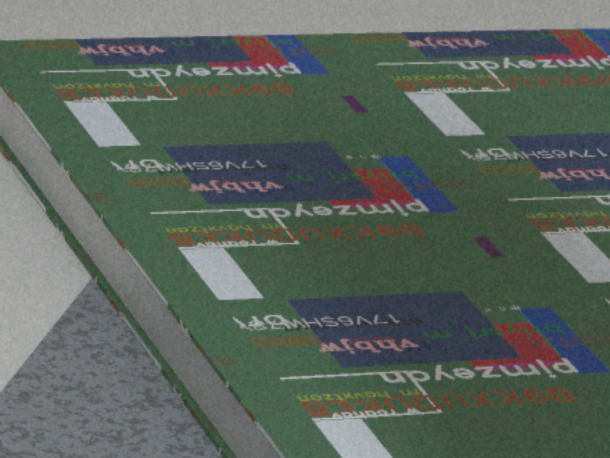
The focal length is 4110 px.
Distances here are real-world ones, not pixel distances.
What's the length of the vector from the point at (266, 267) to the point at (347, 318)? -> Straight line: 2.3 cm.
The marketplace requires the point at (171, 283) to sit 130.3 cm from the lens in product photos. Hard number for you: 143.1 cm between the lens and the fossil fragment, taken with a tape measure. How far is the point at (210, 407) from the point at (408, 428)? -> 3.8 cm or so.
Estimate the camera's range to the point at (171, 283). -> 68 cm.
